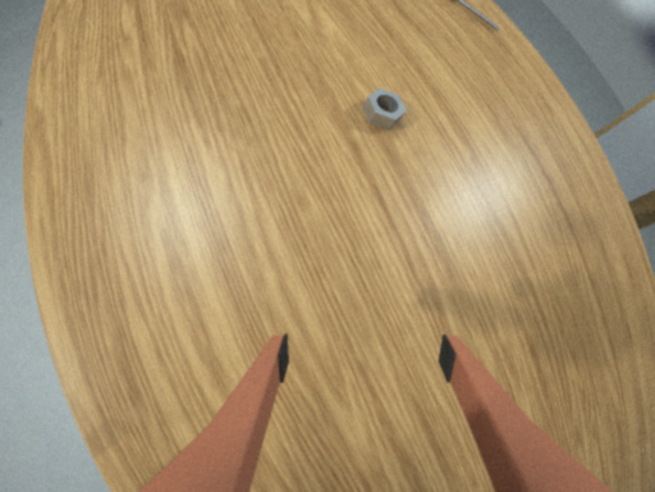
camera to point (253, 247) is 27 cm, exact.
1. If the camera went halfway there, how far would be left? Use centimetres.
13.5
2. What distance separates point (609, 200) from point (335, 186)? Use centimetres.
51.8
